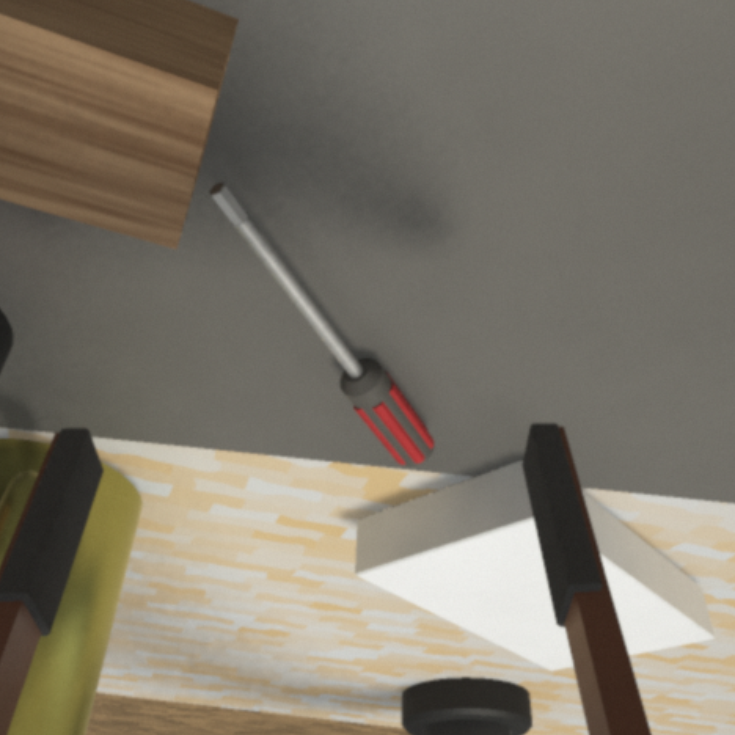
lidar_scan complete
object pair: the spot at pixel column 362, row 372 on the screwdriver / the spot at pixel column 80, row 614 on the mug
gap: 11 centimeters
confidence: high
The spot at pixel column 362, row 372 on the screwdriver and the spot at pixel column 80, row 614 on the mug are 11 centimeters apart.
